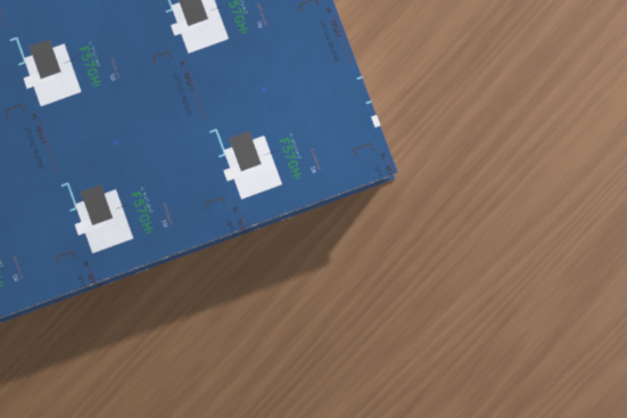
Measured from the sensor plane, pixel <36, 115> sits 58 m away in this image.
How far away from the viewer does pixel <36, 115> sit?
That 58 m doesn't fit this picture. I'd estimate 58 centimetres.
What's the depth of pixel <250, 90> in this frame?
about 58 centimetres
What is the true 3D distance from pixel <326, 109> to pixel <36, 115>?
about 10 centimetres
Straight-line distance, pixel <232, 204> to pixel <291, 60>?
about 6 centimetres
